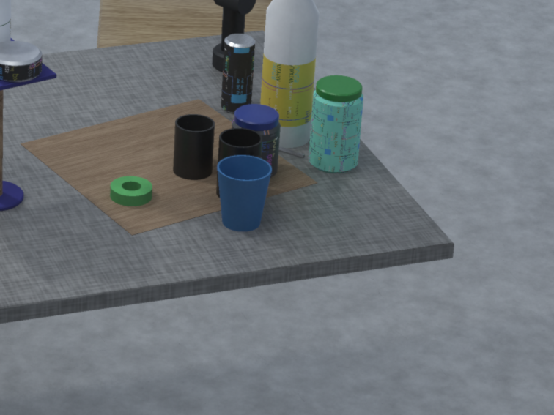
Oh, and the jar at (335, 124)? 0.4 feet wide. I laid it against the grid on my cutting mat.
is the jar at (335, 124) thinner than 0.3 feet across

No.

